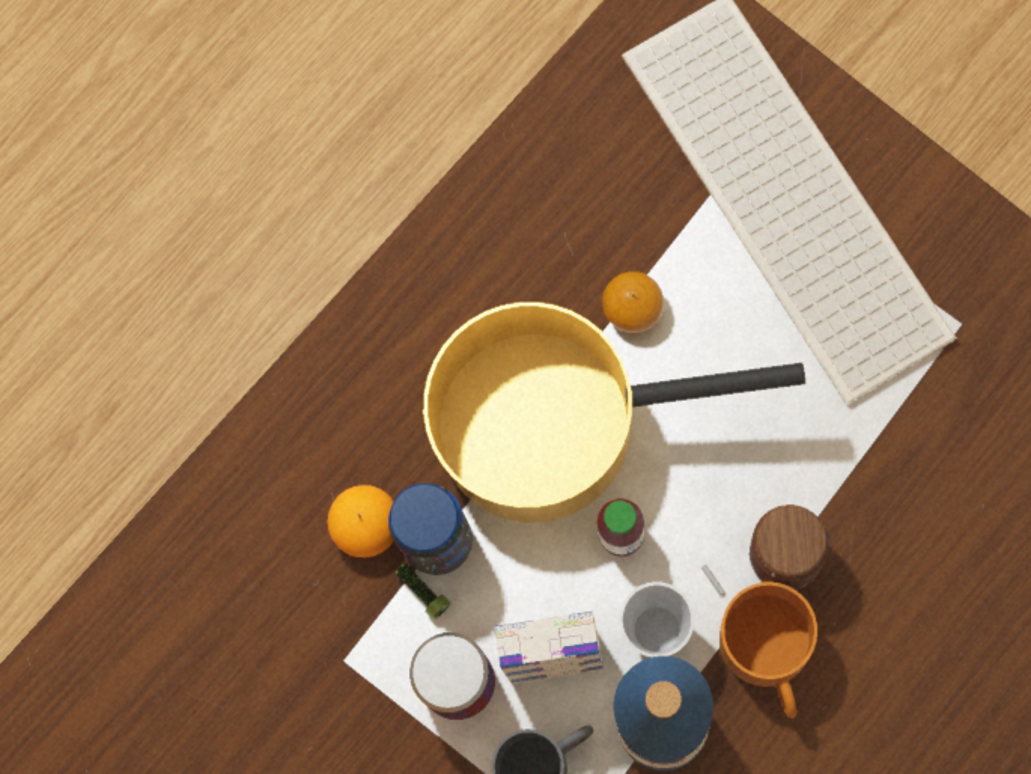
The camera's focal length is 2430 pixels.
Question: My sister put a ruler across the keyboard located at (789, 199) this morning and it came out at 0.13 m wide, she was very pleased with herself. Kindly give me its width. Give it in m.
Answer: 0.13

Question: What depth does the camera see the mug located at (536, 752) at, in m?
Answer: 2.34

